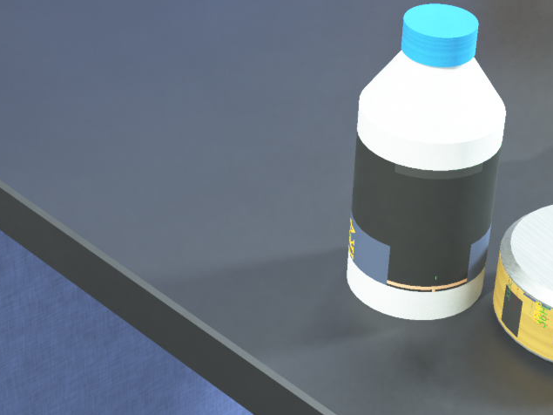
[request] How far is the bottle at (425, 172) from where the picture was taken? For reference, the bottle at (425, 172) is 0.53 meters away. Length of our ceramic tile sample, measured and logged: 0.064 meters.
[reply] It's 0.53 meters away.
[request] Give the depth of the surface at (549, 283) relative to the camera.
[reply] 0.536 meters.
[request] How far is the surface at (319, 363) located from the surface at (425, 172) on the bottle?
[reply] 0.079 meters
